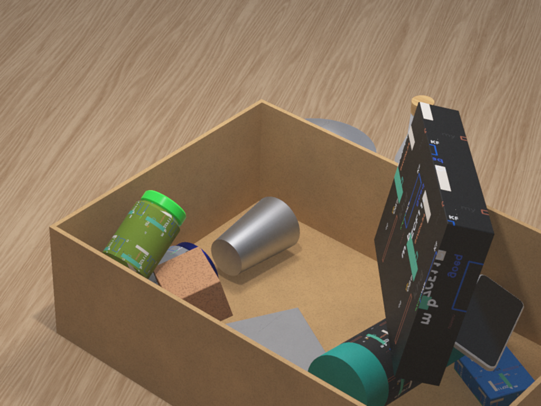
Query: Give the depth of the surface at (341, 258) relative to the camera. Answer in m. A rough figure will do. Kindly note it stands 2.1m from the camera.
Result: 2.1
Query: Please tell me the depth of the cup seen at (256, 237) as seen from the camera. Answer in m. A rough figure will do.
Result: 2
